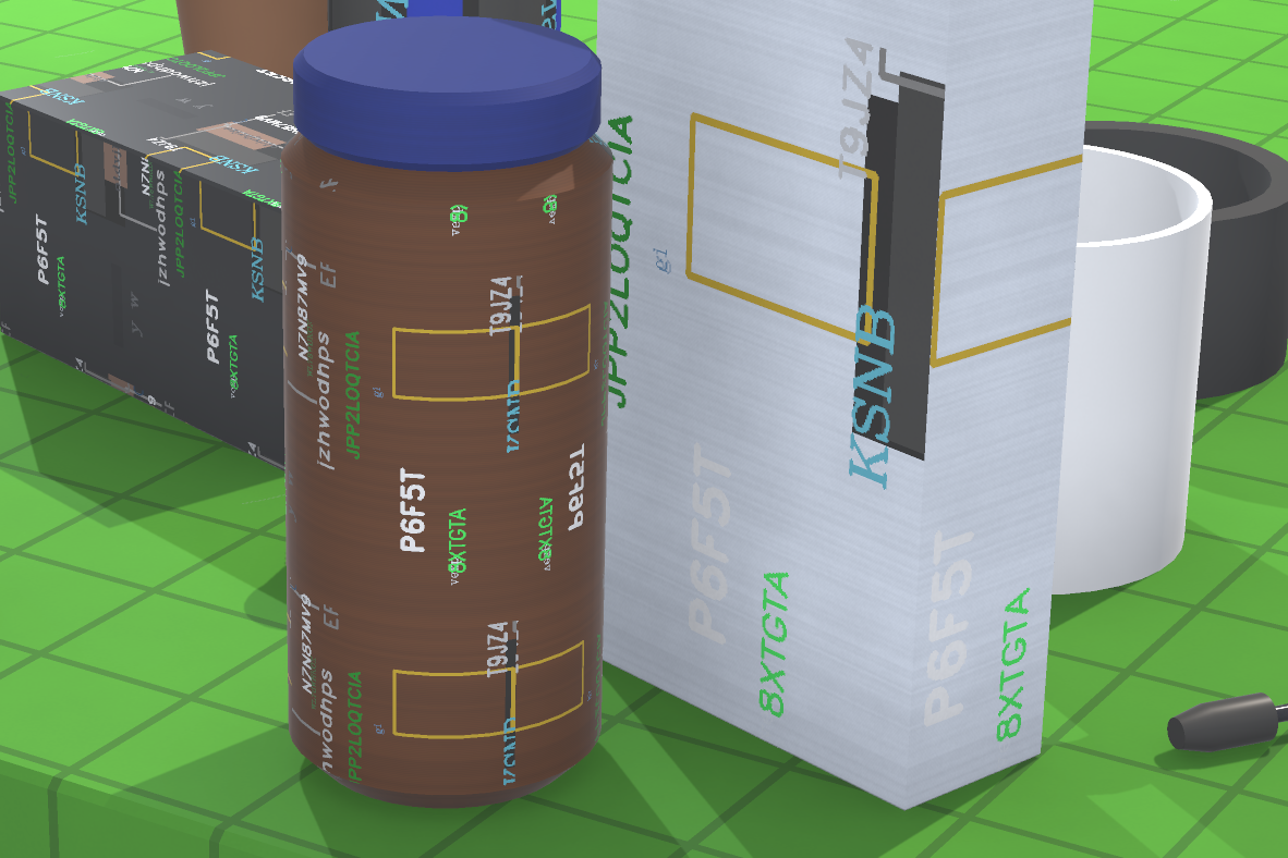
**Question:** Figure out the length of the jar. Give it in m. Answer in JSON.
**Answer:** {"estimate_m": 0.154}

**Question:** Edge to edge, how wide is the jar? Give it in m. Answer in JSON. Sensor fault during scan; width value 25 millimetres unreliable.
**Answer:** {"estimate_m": 0.062}

